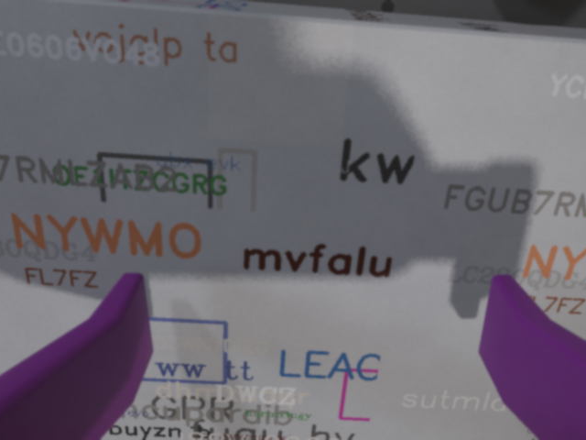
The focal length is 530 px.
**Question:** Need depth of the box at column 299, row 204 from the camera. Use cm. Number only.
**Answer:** 12.7

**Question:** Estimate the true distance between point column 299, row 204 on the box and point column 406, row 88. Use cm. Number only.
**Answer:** 3.6

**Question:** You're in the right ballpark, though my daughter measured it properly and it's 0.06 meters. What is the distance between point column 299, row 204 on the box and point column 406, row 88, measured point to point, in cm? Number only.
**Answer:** 6

